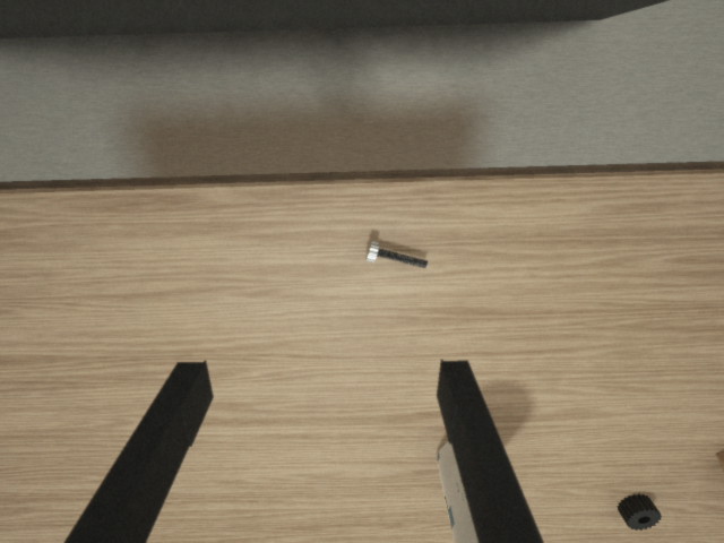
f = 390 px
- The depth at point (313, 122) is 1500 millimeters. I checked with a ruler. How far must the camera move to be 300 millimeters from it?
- 1200 millimeters
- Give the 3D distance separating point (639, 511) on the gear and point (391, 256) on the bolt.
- 463 millimeters
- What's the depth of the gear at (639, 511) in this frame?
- 477 millimeters
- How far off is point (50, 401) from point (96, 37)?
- 1486 millimeters
